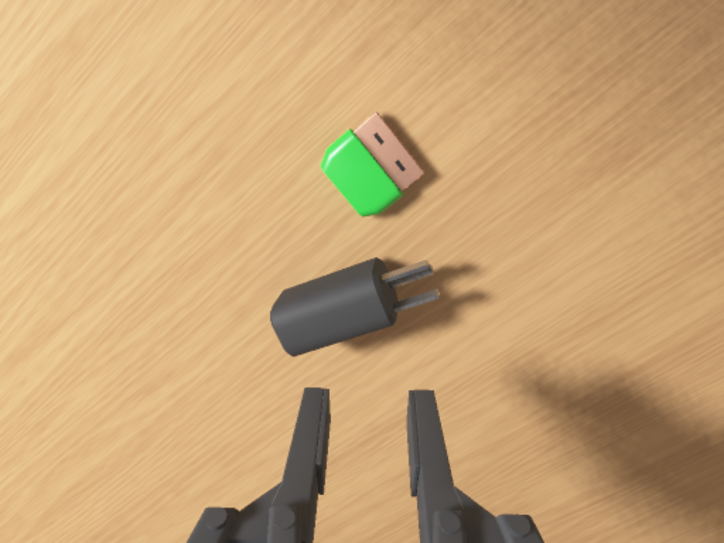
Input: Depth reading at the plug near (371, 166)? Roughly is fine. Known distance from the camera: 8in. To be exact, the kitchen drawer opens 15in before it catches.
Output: 8in.
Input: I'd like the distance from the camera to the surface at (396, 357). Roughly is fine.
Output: 10in.
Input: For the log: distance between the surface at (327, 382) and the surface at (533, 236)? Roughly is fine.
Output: 5in.
